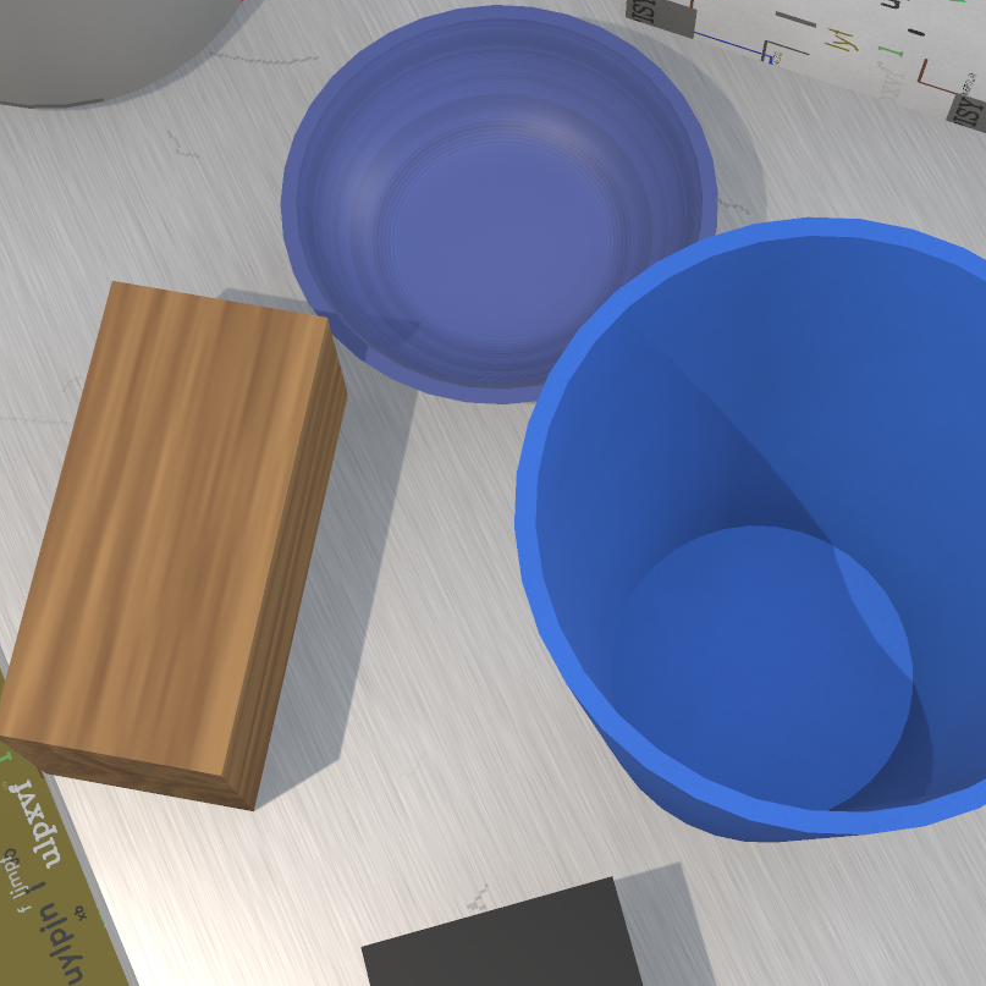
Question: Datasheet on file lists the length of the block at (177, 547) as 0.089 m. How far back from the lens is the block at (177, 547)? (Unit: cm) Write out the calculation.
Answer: True size: about 8.9 cm (from the question)
Endpoints: (119, 786), (228, 301)
Size in the image = sqrt((228 - 119)^2 + (786 - 301)^2) = 497 px
Focal length: about 2090 px
Depth = focal length * true size / size in the image = 2090 * 8.9 / 497 = 37.4 cm
